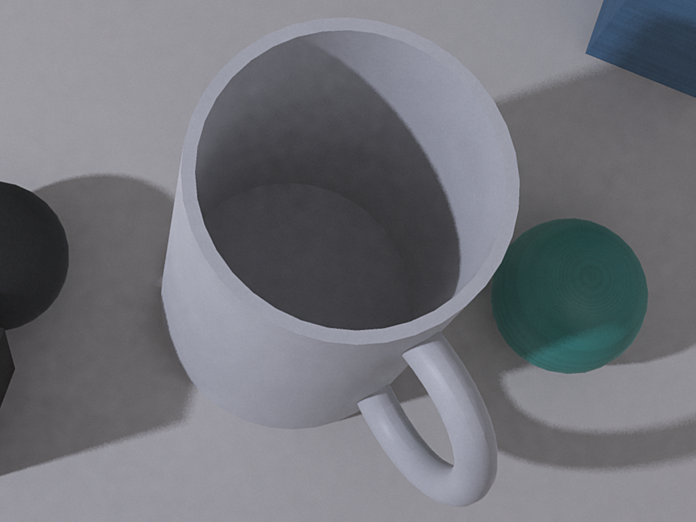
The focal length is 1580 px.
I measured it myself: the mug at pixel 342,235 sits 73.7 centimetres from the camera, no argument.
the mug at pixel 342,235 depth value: 73.7 centimetres
